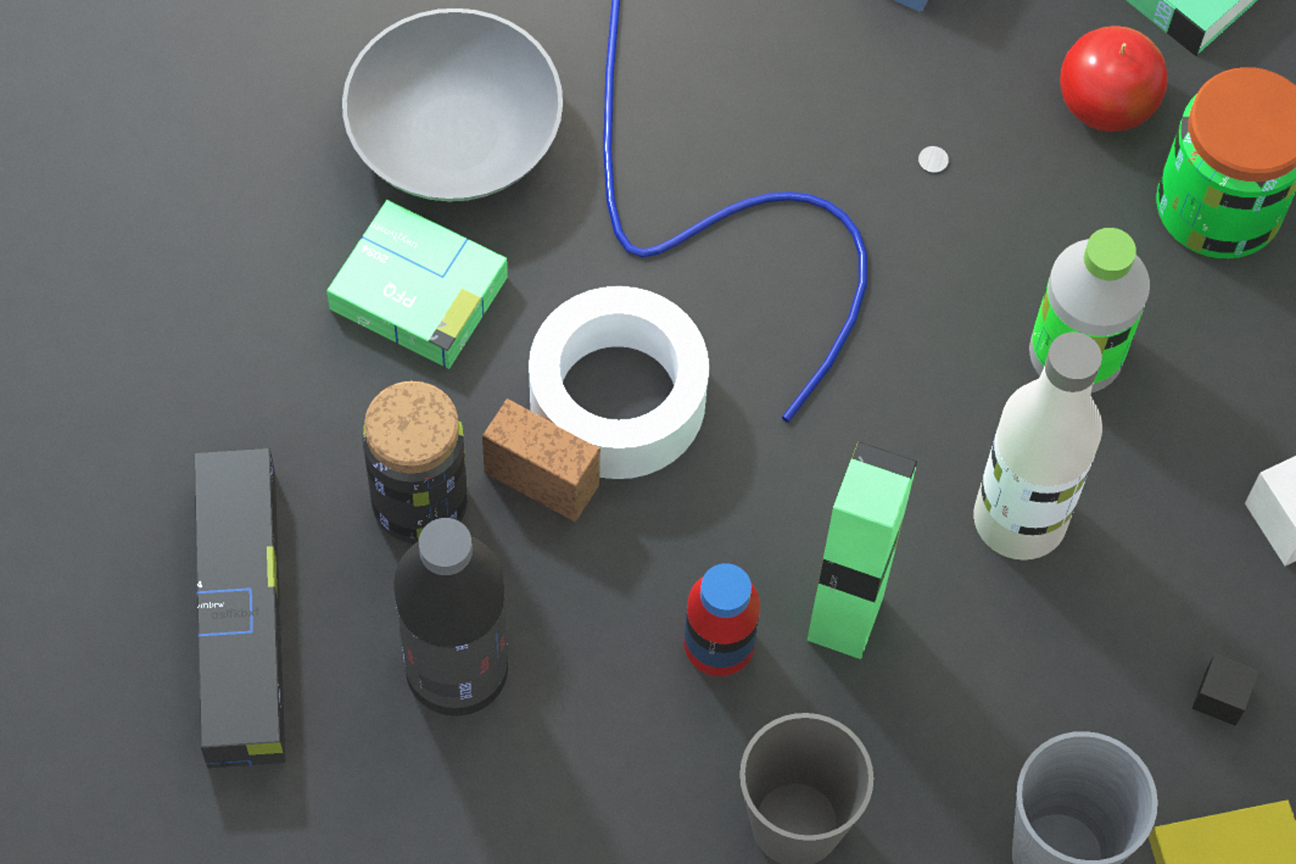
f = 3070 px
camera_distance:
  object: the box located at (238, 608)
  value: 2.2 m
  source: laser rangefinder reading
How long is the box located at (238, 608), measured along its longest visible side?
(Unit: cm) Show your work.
Distance from the camera = 220.0 cm (your figure)
Endpoints: (232, 450), (243, 764)
Size in pixels = sqrt((243 - 232)**2 + (764 - 450)**2) = 314 px
Real size = distance from the camera * size in pixels / focal length = 220.0 * 314 / 3070 = 22.5 cm
